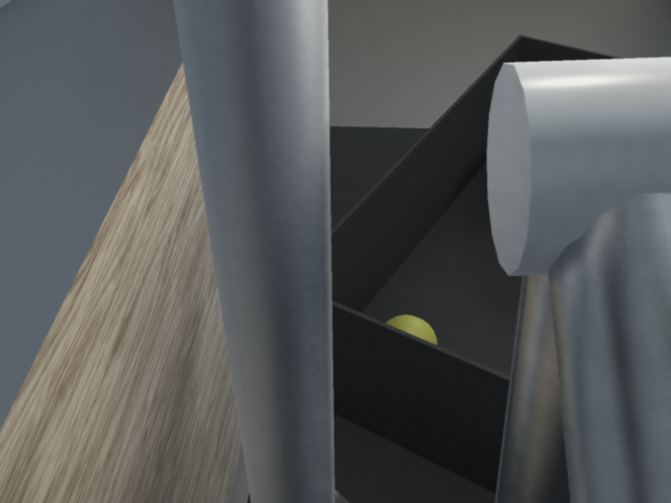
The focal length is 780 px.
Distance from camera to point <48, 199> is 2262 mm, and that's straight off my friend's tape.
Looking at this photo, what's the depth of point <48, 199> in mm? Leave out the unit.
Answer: 2262
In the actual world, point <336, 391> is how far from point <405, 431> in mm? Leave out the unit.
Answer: 83
